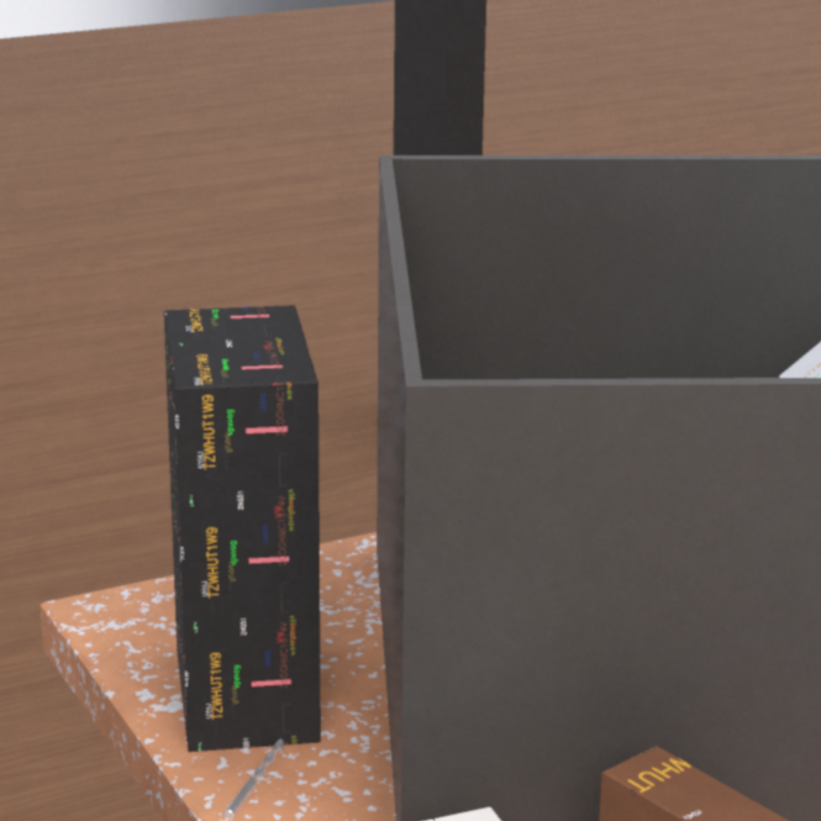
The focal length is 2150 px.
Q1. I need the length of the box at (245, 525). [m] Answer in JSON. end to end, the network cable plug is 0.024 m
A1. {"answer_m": 0.199}

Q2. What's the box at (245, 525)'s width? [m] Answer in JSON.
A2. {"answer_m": 0.063}

